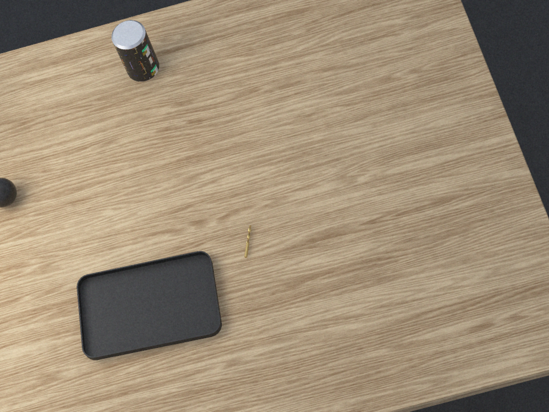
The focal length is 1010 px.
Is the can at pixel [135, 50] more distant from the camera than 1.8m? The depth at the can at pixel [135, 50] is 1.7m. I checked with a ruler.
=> No
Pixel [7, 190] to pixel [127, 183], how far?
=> 0.2m
